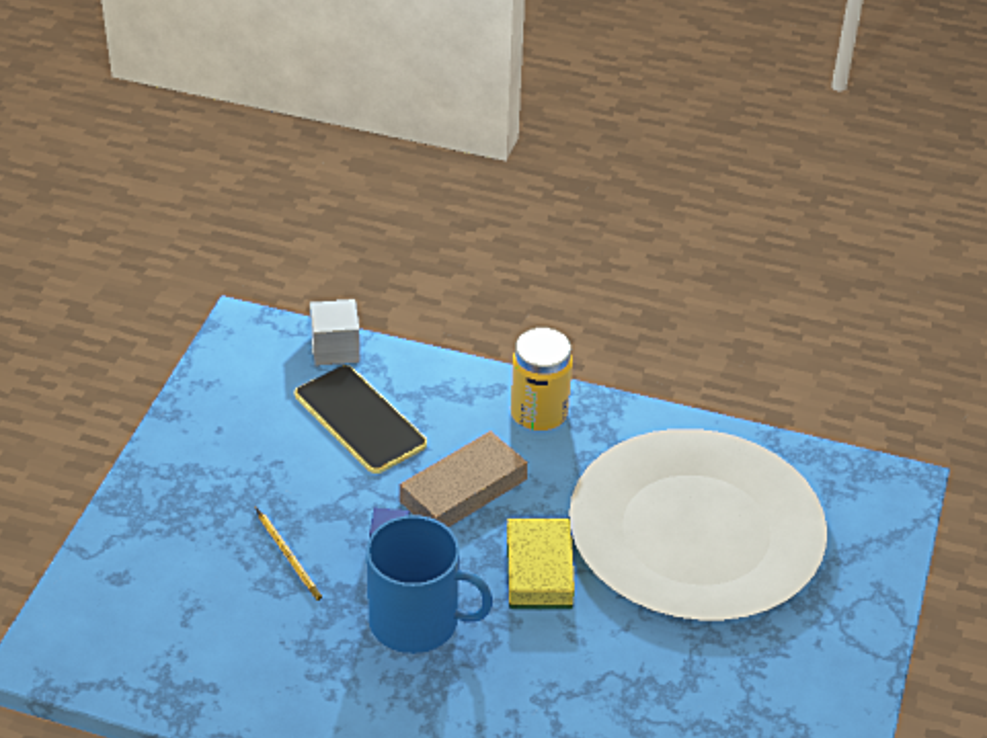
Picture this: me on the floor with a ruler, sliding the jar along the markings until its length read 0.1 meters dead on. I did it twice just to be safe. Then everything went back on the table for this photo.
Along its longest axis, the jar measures 0.1 meters.
